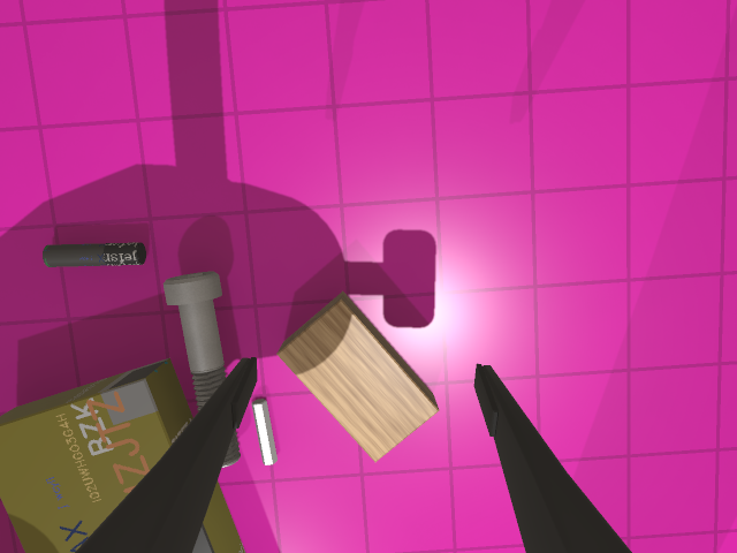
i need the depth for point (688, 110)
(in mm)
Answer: around 250 millimeters
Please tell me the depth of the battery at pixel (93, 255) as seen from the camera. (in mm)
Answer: around 247 millimeters
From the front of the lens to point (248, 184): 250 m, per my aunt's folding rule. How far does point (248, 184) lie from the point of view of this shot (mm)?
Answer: About 253 millimeters, going by the photo. Is 250 m a typo?
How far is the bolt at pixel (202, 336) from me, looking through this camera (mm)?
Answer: around 243 millimeters
